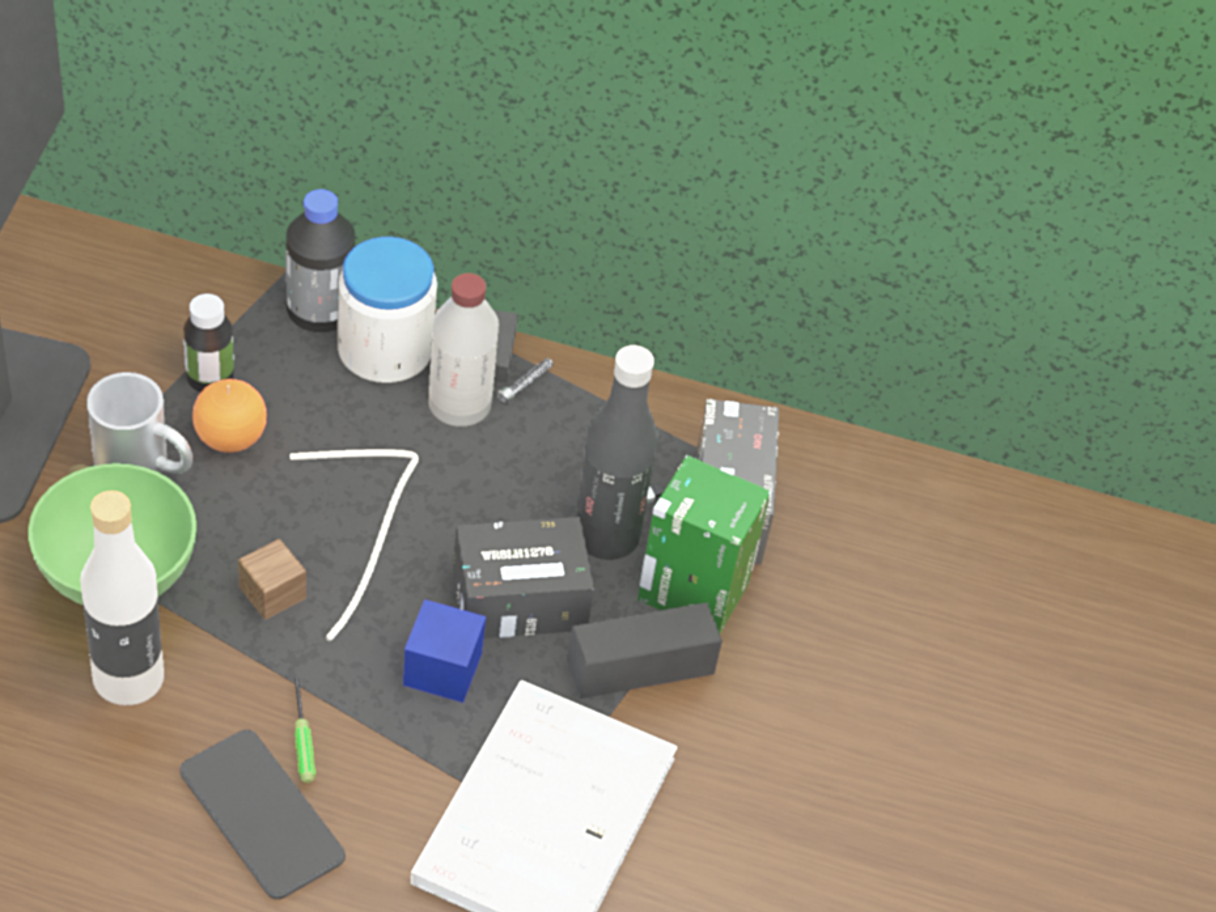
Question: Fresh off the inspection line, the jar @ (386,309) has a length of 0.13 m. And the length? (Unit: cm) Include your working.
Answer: Actual size ~ 13.0 cm (as stated)
Answer: 13.0 cm
